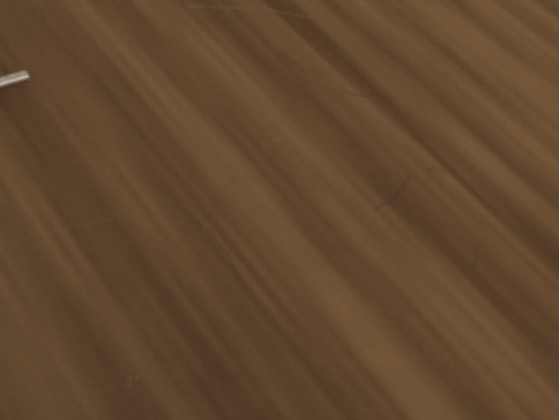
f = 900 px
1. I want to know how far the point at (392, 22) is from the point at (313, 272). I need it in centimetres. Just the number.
9.4
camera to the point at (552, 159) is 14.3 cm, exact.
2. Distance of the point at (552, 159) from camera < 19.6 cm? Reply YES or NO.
YES.
